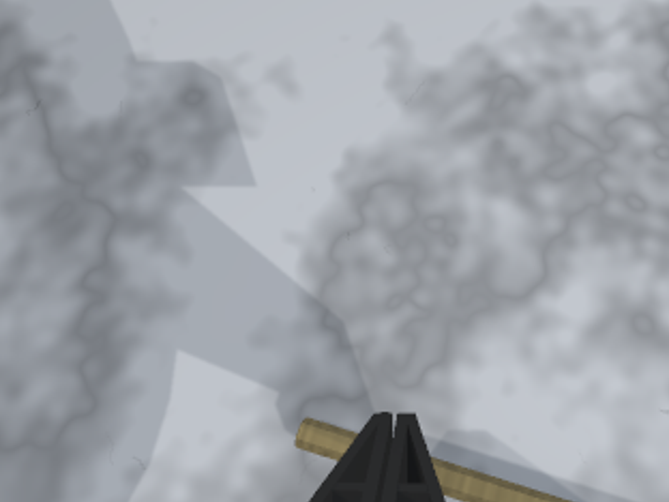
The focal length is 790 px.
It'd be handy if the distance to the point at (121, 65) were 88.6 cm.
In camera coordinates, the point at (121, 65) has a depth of 15.3 cm.
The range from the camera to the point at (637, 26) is 14.2 cm.
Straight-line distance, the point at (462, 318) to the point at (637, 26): 6.7 cm.
